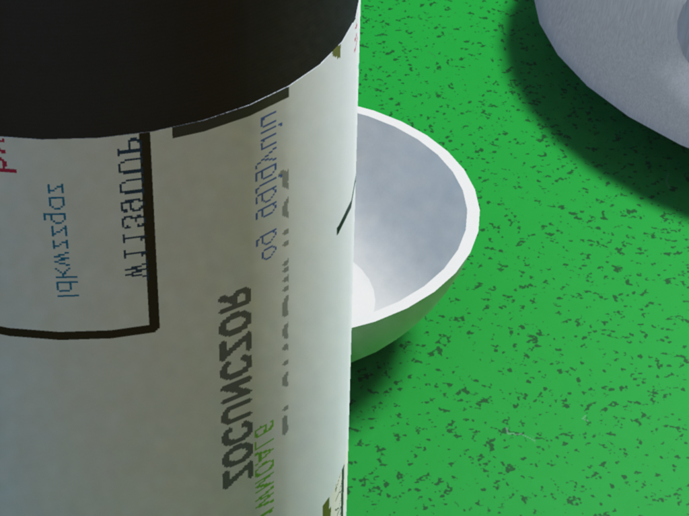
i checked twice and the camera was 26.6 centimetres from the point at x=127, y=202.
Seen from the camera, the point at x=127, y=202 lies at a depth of 26.6 centimetres.
